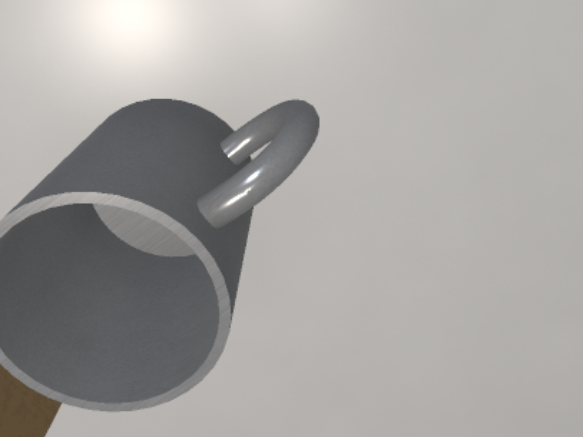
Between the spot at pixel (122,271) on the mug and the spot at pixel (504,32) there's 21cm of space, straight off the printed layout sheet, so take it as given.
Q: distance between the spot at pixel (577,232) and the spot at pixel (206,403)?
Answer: 22.8cm
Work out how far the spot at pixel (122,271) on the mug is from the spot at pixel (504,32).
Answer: 21cm
